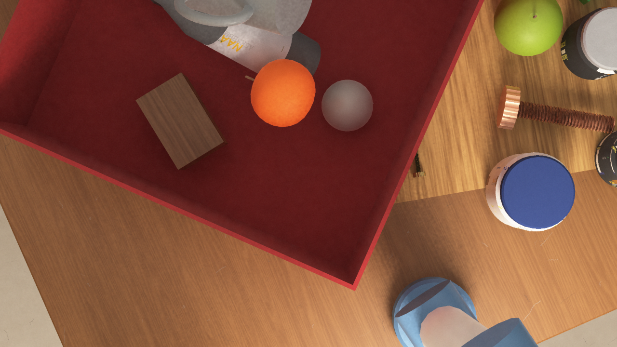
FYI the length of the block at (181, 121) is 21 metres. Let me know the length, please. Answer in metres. Roughly 0.09 metres. The 21 metres figure must have the wrong number or unit.
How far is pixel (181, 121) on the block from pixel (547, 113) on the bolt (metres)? Looks like 0.4 metres.
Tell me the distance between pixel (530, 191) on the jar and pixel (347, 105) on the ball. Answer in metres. Just about 0.21 metres.
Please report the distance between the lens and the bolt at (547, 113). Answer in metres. Its depth is about 1.33 metres.
